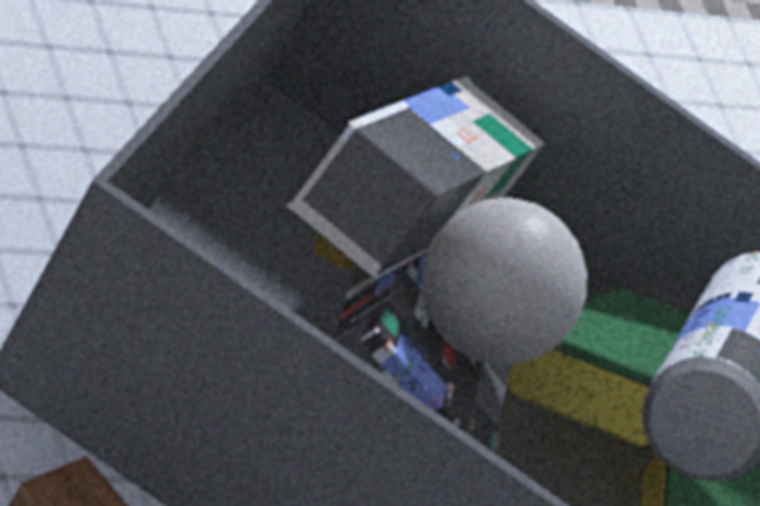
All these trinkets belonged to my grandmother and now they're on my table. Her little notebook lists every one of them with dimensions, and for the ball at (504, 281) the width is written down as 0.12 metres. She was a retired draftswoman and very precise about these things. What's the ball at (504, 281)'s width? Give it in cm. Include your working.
Physical size = 12.0 cm (given)
There's nothing to calculate: the width is 12.0 cm.
